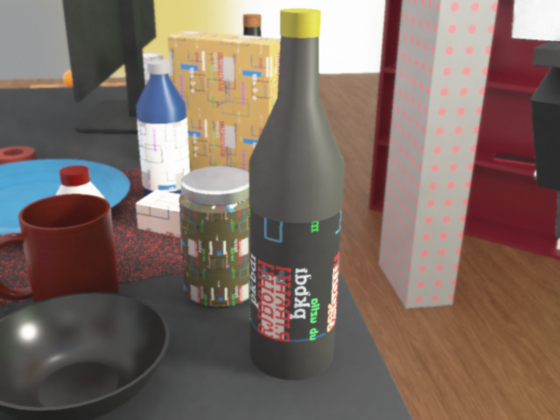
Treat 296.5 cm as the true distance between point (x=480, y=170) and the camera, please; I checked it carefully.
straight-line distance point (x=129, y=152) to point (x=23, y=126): 32.2 cm
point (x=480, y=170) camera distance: 296.5 cm
